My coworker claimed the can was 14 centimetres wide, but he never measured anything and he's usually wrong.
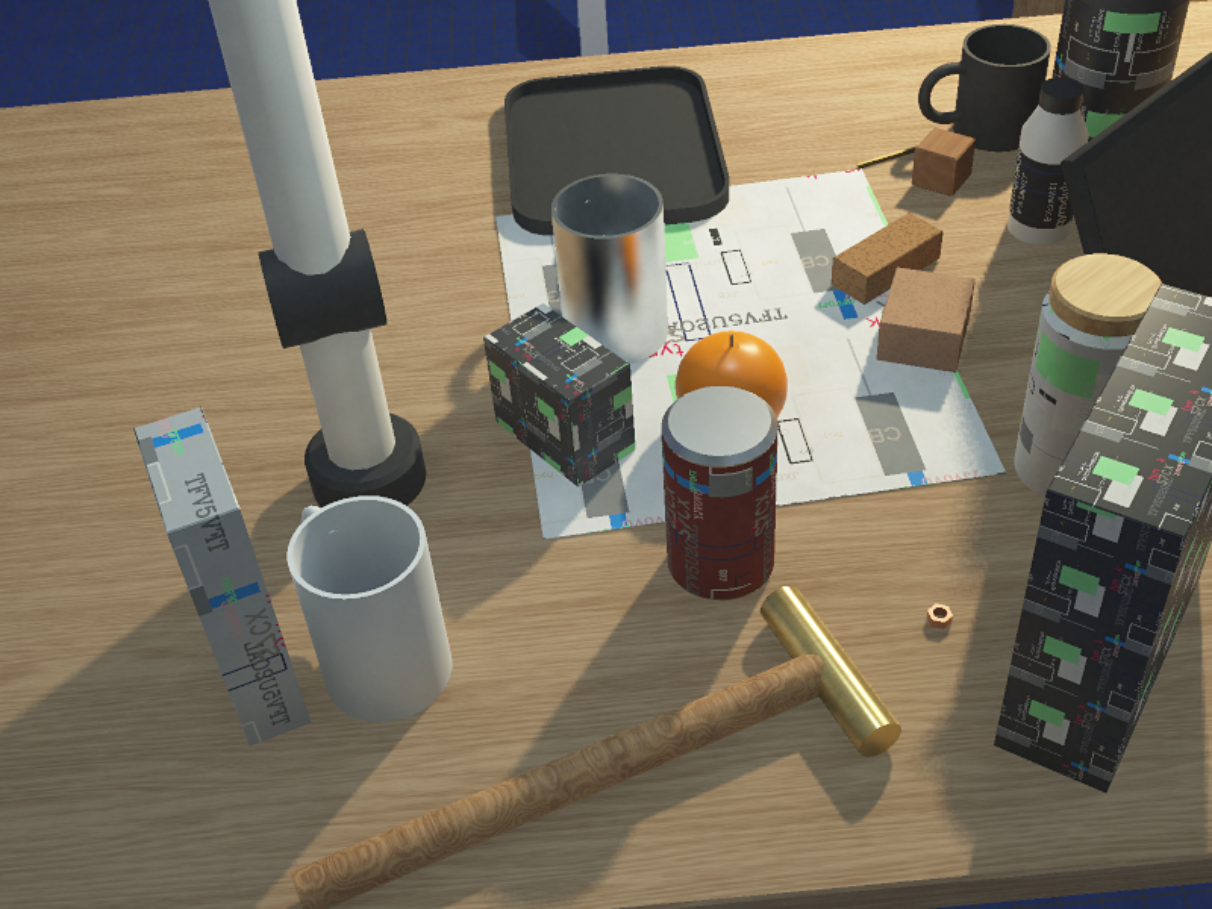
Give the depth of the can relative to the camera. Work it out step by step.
Actual size: about 6.3 cm
Endpoints: (664, 493), (774, 493)
Apparent size = 774 - 664 = 110 px
Focal length: about 1490 px
Distance = focal length * actual size / apparent size = 1490 * 6.3 / 110 = 85.3 cm
